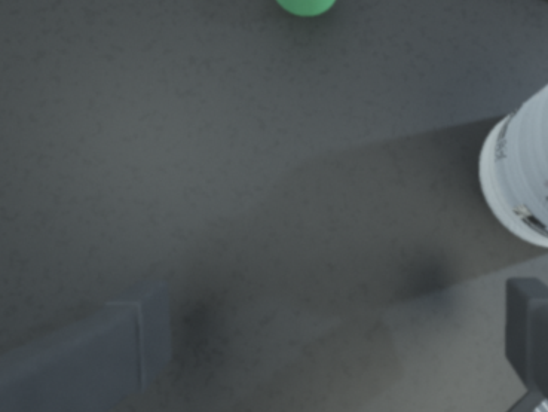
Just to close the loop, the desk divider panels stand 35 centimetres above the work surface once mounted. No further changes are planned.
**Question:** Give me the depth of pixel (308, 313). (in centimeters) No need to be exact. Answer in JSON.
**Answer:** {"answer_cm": 17}

